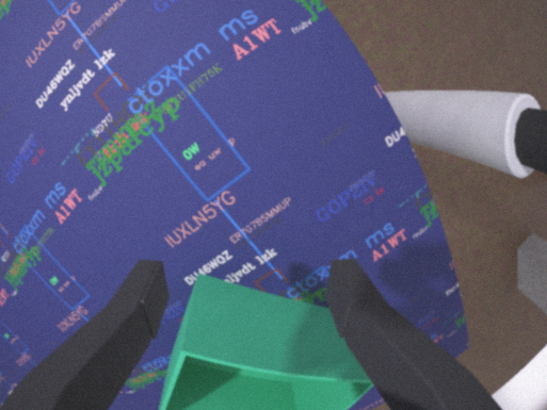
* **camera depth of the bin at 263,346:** 176 mm
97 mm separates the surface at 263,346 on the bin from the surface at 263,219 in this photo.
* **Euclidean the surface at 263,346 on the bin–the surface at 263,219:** 97 mm
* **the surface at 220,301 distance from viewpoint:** 204 mm
